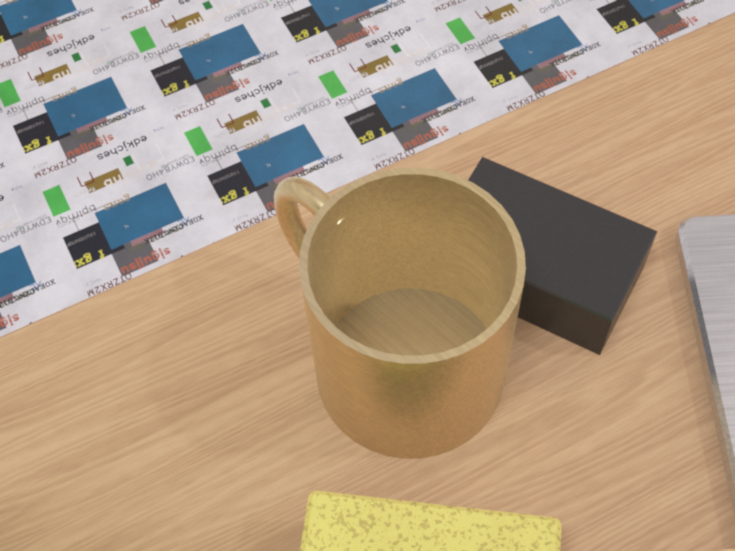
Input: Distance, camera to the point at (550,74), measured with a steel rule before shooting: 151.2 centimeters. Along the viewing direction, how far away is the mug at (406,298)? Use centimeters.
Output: 56
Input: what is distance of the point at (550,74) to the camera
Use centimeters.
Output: 151.2
